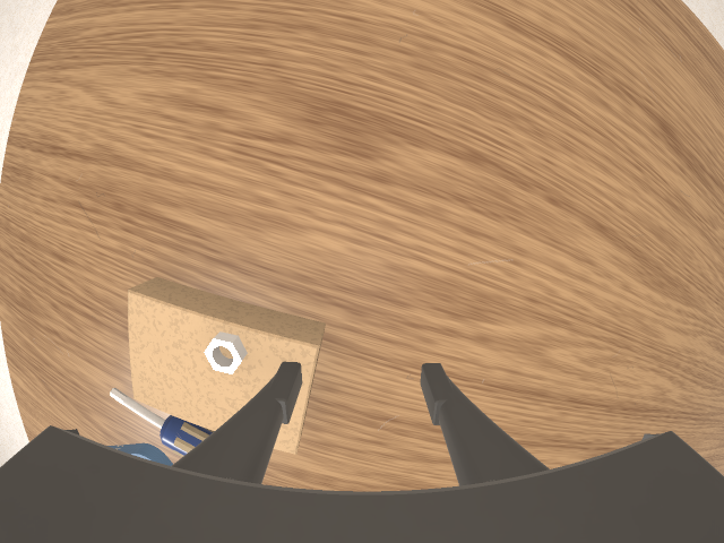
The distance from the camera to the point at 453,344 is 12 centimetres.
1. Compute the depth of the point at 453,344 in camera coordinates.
12 centimetres.
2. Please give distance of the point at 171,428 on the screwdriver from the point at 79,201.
11 centimetres.
